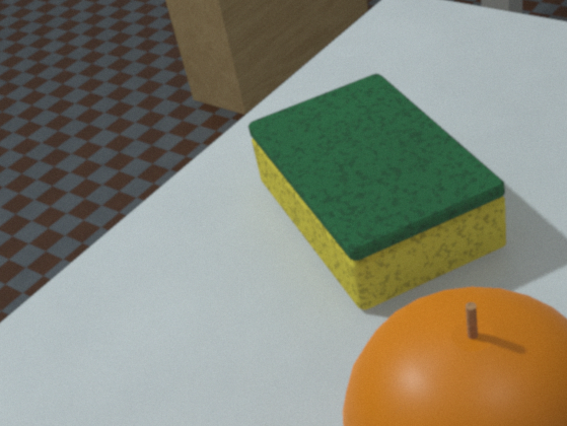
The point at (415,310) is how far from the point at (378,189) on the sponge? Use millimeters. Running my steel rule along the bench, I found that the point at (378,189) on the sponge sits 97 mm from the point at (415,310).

97 millimetres.

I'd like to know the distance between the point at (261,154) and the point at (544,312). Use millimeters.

168 millimetres.

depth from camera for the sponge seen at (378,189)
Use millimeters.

328 millimetres.

